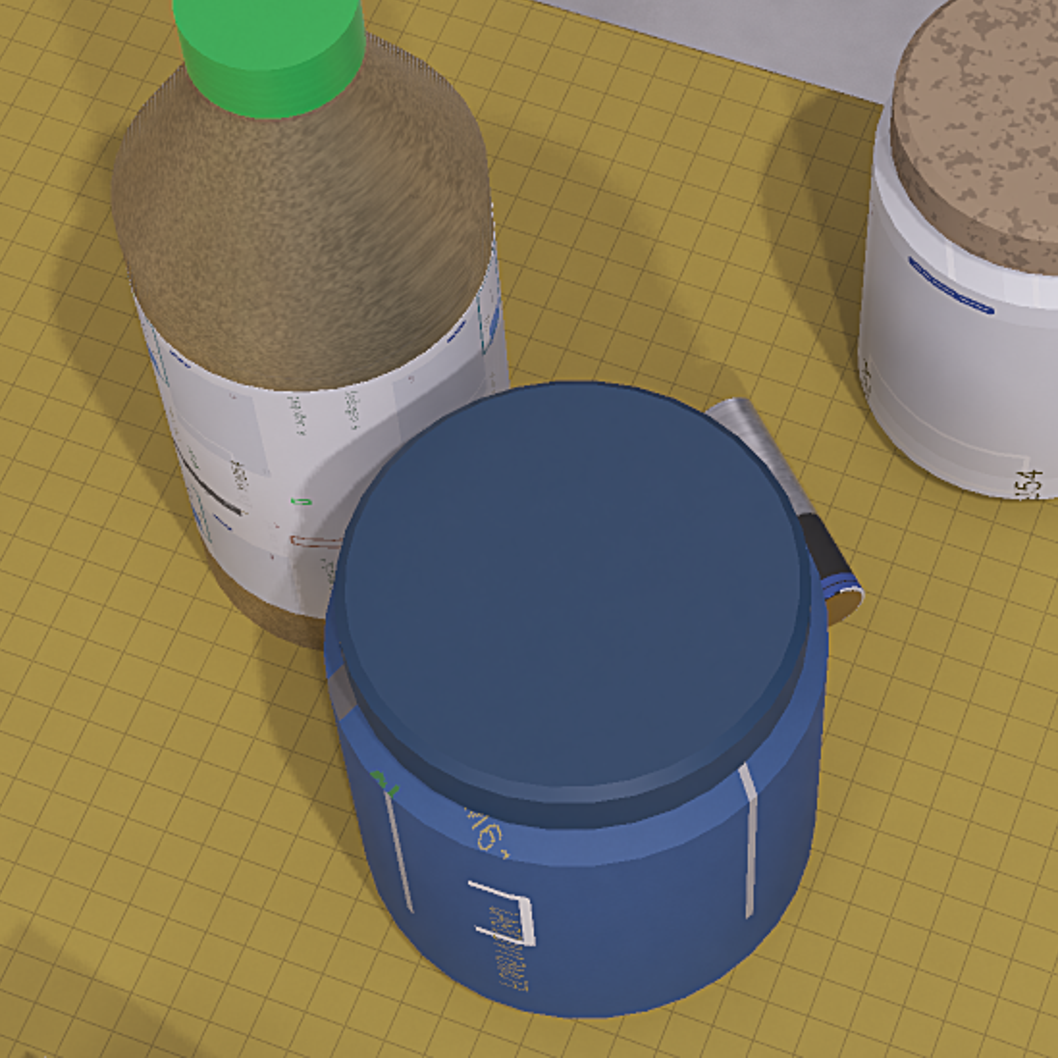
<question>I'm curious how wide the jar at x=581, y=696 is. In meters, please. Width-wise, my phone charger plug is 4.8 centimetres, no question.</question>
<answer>My estimate is 0.085 meters.</answer>
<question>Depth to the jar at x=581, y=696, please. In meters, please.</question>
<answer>Its depth is about 0.546 meters.</answer>
